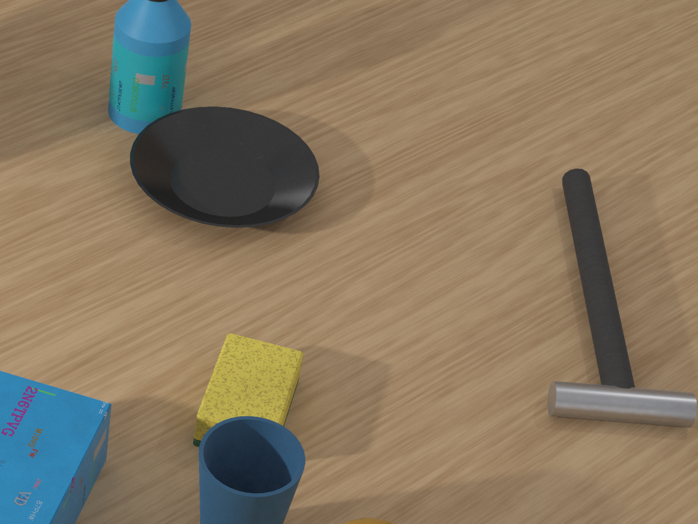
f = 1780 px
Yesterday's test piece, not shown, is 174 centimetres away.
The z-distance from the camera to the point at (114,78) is 152 centimetres.
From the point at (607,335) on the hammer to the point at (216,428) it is 37 centimetres.
